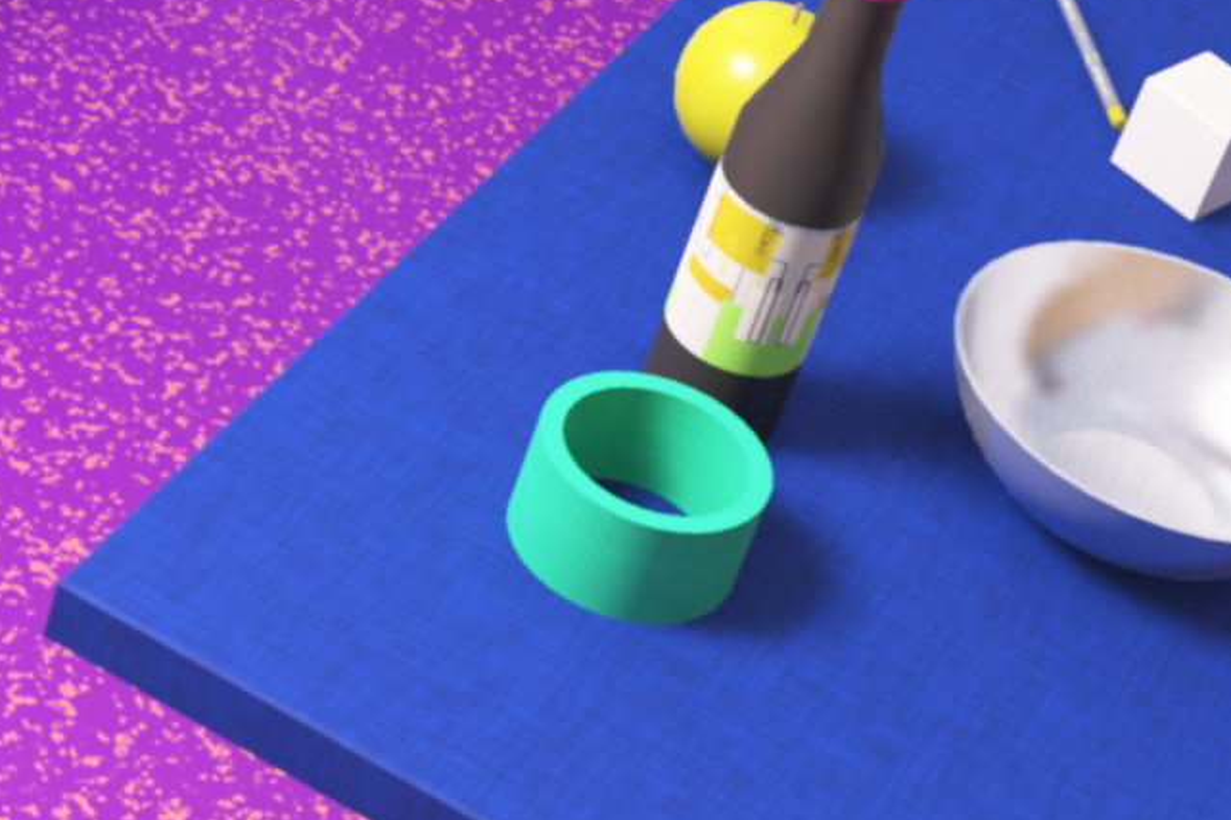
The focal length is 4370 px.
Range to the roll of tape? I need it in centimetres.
165 cm
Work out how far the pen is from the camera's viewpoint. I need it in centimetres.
208 cm
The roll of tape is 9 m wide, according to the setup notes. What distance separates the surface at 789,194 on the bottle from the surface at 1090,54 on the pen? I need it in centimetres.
43 cm
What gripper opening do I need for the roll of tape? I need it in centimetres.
Roughly 9 cm. The 9 m figure must have the wrong number or unit.
